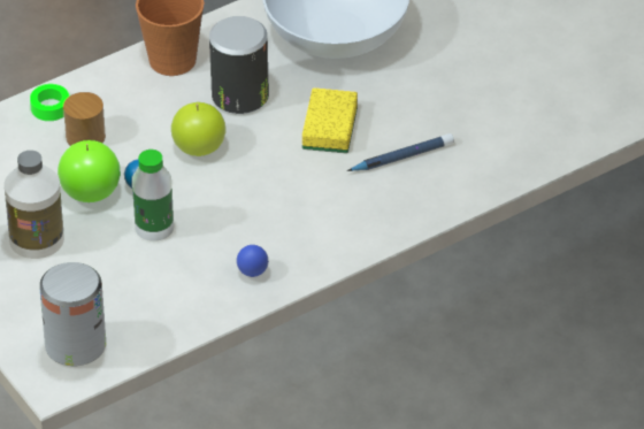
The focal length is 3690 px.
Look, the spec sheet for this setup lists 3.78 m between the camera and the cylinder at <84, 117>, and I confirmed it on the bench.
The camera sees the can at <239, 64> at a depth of 3.79 m.
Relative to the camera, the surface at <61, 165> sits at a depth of 3.73 m.
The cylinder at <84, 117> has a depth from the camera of 3.78 m.
